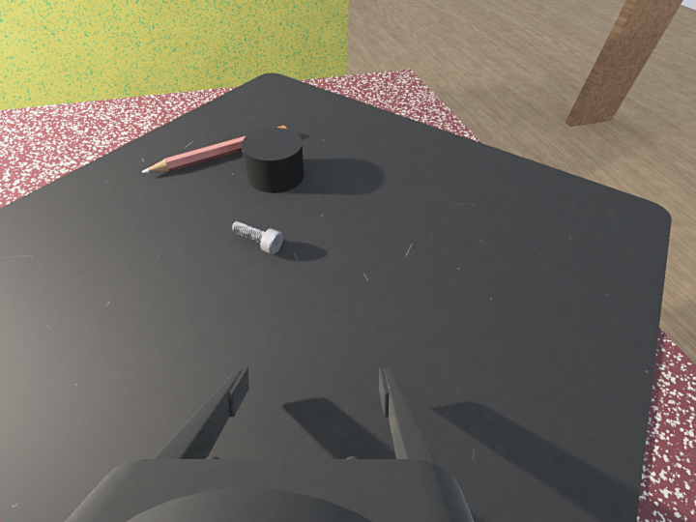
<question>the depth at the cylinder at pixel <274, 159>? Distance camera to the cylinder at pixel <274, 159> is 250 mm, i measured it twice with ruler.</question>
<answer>250 mm</answer>
